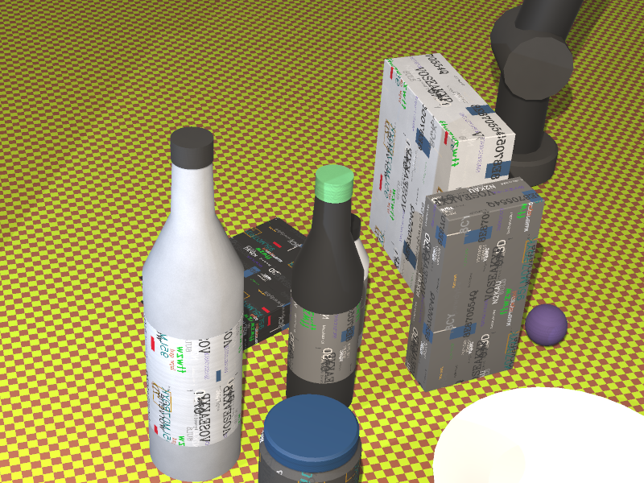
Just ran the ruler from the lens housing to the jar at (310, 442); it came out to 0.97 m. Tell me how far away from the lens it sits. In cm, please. 97
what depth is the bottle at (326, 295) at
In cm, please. 107.7
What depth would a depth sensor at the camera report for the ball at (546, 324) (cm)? 124.4
